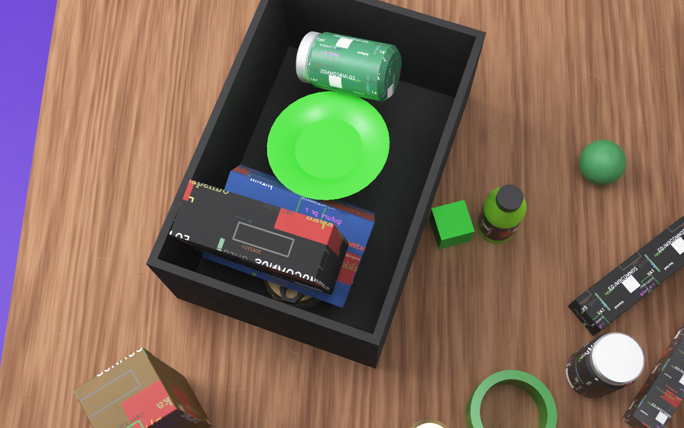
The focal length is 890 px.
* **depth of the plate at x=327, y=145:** 102.3 cm.
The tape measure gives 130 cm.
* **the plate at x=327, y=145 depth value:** 130 cm.
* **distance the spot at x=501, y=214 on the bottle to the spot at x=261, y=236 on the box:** 37.9 cm.
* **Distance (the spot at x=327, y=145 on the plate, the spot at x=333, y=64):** 11.8 cm.
